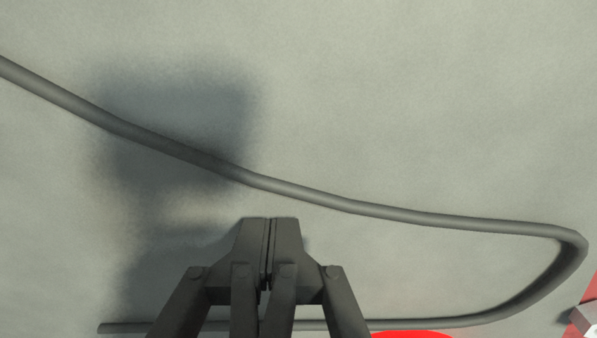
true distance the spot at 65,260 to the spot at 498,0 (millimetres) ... 199
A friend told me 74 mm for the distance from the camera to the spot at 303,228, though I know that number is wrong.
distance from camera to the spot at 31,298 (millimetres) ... 150
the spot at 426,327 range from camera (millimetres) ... 149
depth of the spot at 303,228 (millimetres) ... 116
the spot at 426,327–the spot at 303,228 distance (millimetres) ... 98
